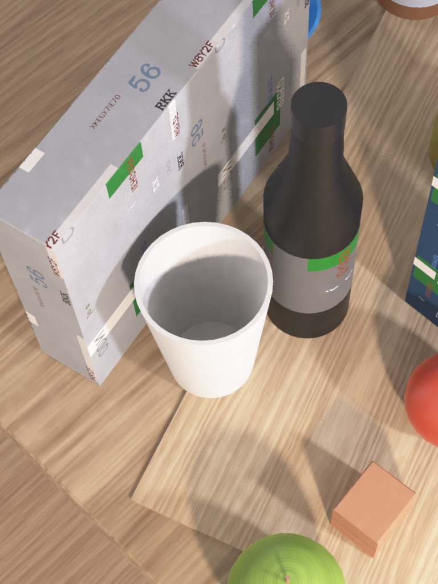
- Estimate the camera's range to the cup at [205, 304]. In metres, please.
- 0.796 m
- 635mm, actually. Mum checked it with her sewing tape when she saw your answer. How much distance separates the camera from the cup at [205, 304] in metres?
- 0.635 m
